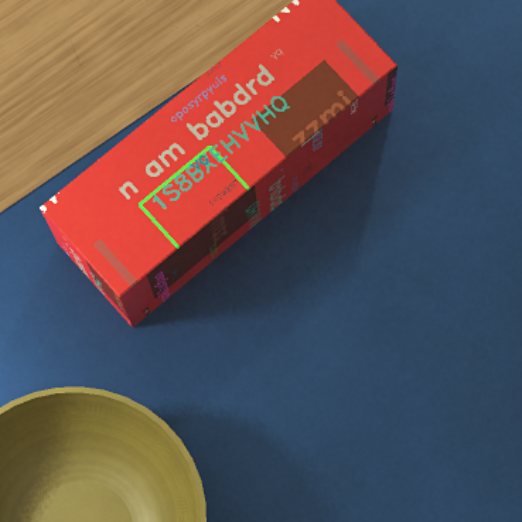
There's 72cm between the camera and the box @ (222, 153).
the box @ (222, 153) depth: 72cm.
